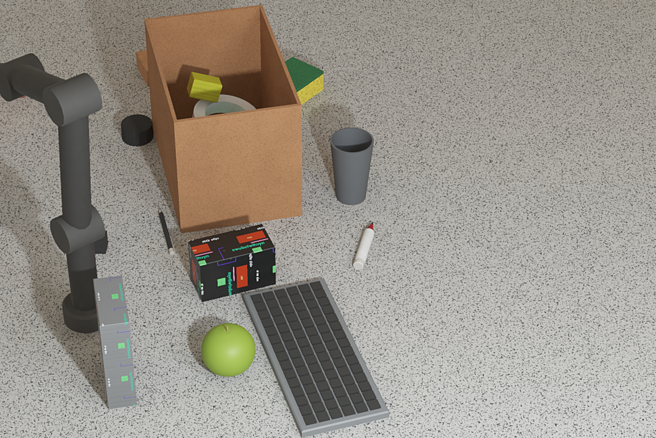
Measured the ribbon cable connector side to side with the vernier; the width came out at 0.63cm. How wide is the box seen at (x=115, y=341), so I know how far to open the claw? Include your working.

Depth ≈ 226.7 cm
Opposite edges: (100, 343), (130, 340)
Span in pixels = √((130 - 100)² + (343 - 340)²) = 30 px
Focal length ≈ 1650 px
Physical span = depth · span in pixels / focal length = 226.7 · 30 / 1650 = 4.1 cm
